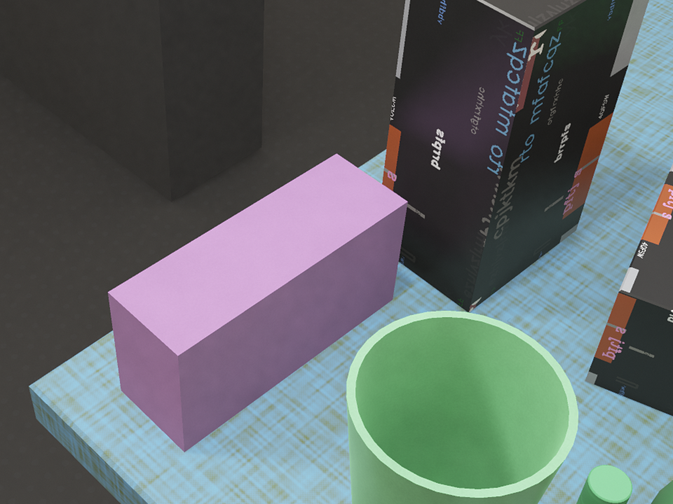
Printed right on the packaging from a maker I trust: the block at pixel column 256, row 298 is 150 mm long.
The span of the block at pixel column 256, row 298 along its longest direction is 150 mm.
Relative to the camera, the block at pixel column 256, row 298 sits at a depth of 423 mm.
